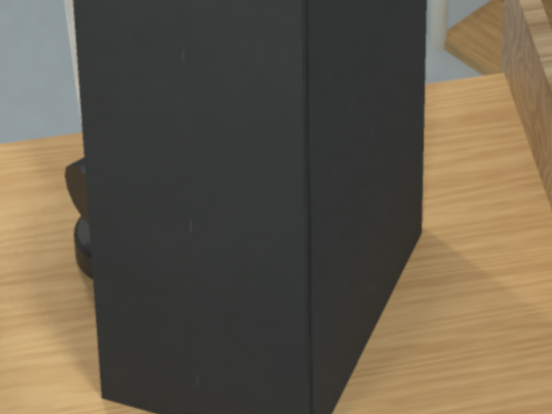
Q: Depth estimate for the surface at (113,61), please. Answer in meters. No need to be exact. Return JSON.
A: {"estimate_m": 2.9}
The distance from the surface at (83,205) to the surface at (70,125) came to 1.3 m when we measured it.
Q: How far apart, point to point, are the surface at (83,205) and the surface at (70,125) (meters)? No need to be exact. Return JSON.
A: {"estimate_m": 1.3}
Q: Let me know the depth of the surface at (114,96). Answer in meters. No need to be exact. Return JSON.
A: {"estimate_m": 2.9}
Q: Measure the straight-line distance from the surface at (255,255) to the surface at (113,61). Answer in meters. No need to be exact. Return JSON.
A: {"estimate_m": 0.2}
